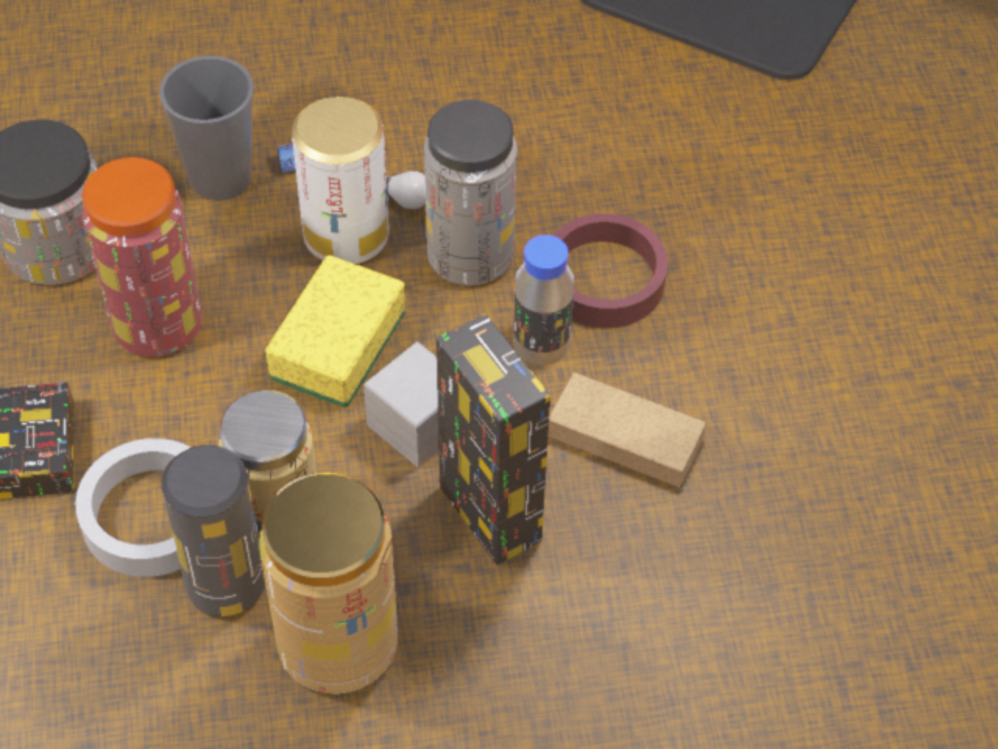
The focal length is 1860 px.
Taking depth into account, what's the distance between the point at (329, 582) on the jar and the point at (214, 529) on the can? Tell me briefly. Around 98 millimeters, point to point.
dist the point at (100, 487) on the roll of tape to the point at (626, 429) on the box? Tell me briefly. Around 368 millimeters.
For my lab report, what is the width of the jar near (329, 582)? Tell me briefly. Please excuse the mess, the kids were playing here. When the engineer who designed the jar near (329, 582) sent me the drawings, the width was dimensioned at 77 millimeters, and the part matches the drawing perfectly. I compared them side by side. 77 millimeters wide.
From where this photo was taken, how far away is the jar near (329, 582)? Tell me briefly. The depth is 1102 millimeters.
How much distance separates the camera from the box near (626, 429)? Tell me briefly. 1318 millimeters from the camera.
